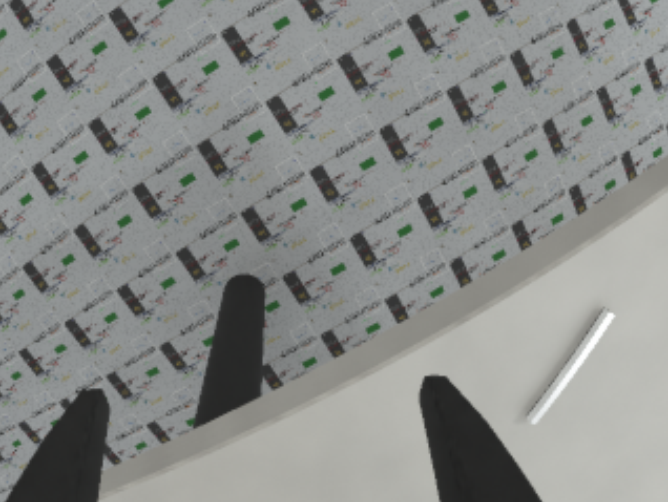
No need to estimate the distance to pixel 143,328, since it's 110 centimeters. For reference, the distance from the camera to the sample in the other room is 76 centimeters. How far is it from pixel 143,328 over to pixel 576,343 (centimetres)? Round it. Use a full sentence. Measured in 3D, the distance from pixel 143,328 to pixel 576,343 is 101 centimeters.
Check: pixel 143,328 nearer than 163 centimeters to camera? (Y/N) Y
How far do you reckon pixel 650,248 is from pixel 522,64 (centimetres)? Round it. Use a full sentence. From pixel 650,248 to pixel 522,64 it is 89 centimeters.
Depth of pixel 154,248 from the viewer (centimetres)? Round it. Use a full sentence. The camera sees pixel 154,248 at a depth of 105 centimeters.
